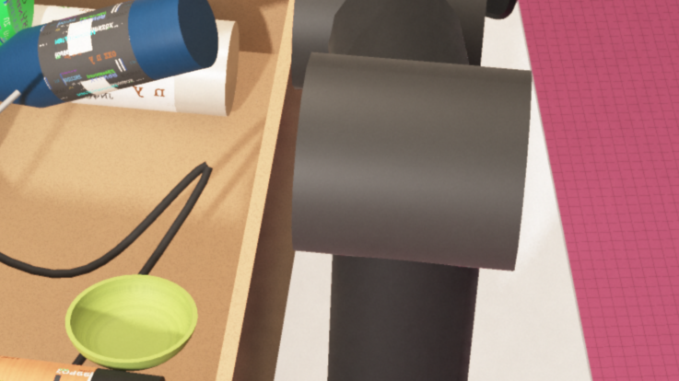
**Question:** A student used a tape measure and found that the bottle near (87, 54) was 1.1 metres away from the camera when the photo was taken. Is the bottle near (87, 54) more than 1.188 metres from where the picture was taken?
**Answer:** no

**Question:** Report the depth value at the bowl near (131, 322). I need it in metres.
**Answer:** 0.991

